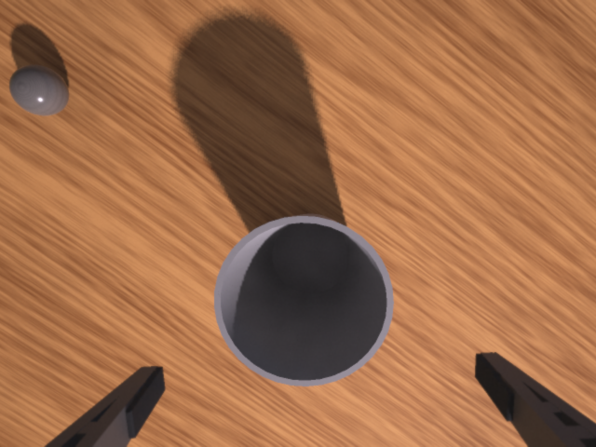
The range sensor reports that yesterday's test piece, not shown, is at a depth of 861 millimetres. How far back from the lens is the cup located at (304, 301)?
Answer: 248 millimetres.
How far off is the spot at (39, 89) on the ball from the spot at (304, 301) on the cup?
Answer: 195 millimetres.
